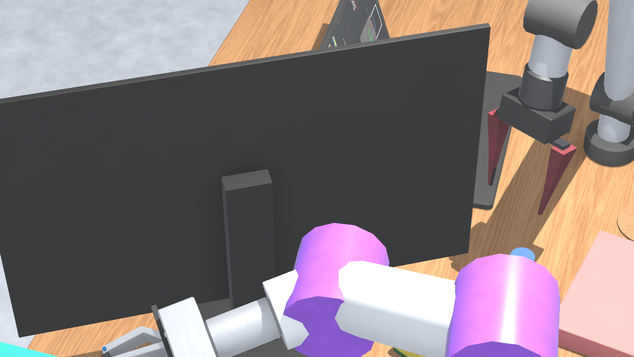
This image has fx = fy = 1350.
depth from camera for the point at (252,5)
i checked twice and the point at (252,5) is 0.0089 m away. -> 0.0089 m can't be right. It looks like about 2.31 m.
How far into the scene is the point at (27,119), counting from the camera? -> 1.44 m
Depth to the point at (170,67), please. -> 3.36 m
